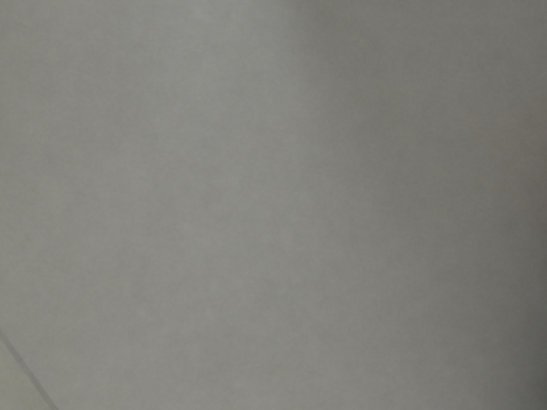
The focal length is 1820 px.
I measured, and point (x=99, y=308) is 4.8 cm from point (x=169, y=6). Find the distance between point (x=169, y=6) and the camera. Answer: 27.3 cm
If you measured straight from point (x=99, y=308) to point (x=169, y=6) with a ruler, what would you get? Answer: 4.8 cm
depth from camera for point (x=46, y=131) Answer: 26.5 cm
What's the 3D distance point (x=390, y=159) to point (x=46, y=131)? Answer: 5.1 cm
